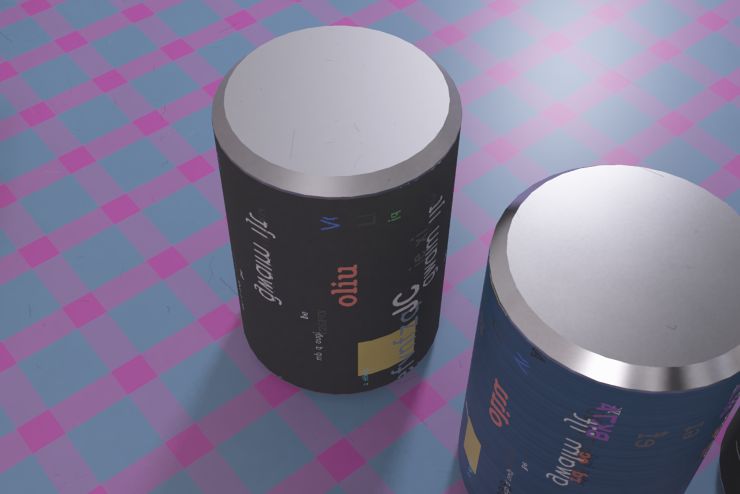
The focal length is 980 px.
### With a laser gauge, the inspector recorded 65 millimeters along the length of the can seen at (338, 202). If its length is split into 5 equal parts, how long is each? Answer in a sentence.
Going by the figure you gave, it's 13 millimeters.

